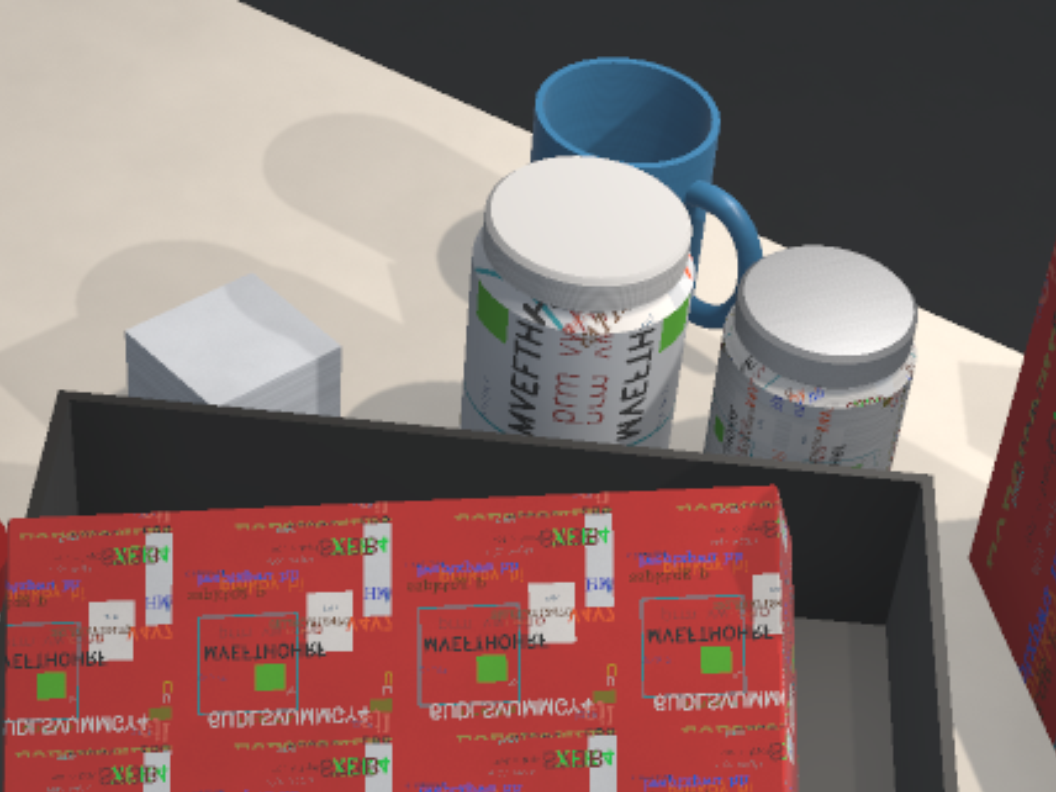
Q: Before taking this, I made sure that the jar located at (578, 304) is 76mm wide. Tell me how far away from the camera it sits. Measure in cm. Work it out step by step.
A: True size ≈ 7.6 cm (your figure)
Edge pixels: (468, 287), (687, 308)
Size in pixels = √((687 - 468)² + (308 - 287)²) = 220 px
Focal length ≈ 2610 px
Depth = focal length × true size / size in pixels = 2610 × 7.6 / 220 = 90.2 cm
